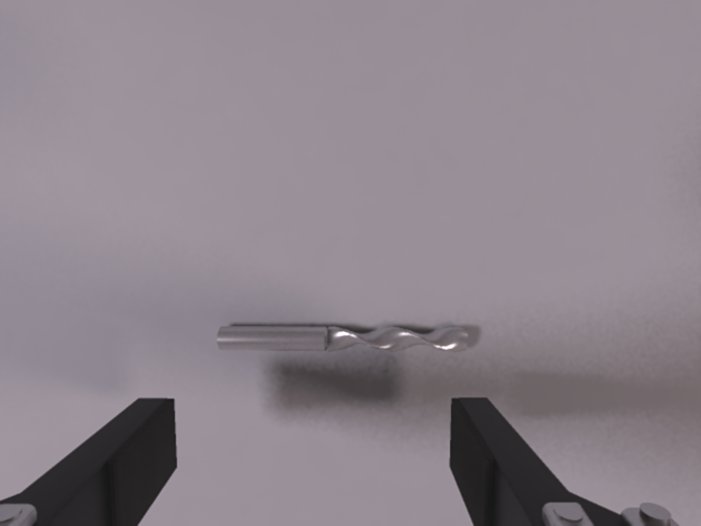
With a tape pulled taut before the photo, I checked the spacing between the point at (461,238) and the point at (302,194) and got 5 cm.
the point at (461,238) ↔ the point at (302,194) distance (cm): 5
